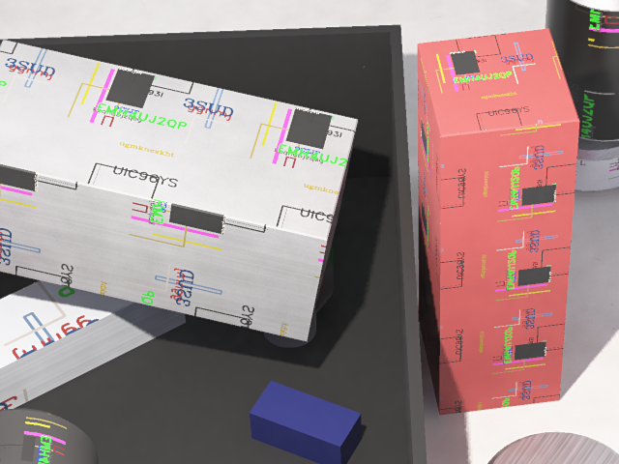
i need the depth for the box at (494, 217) ~40.1 inches
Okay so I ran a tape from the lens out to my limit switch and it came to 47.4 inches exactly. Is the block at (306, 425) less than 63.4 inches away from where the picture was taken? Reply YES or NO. YES
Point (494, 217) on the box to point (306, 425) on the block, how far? ~6.5 inches
